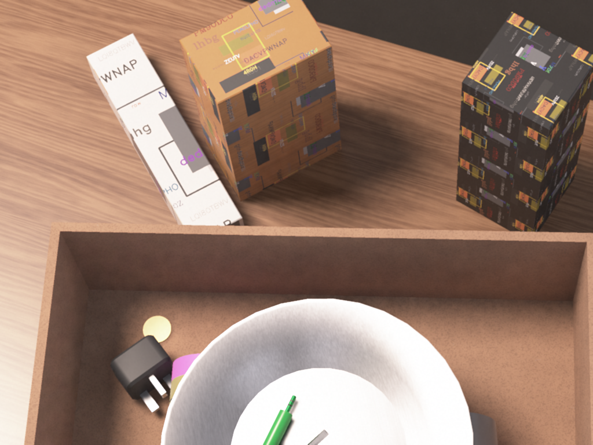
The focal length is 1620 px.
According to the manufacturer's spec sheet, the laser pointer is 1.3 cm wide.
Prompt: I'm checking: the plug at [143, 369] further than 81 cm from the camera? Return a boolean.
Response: True

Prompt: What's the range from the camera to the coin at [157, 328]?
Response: 129 cm.

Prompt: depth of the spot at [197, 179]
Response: 130 cm.

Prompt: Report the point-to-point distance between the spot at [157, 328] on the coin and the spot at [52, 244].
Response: 13 cm.

